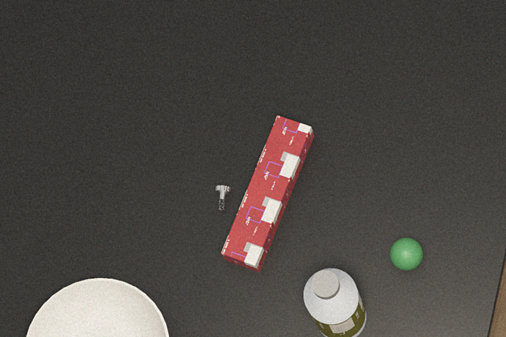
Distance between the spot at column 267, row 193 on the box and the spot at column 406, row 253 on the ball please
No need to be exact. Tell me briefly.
About 0.2 m, straight-line.
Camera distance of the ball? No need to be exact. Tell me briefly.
Somewhere near 1.8 m.
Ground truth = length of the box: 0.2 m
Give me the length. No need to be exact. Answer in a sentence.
The stated value is 0.2 m.
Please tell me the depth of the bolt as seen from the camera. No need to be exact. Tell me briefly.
1.9 m from the camera.
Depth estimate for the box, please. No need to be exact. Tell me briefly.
1.9 m from the camera.
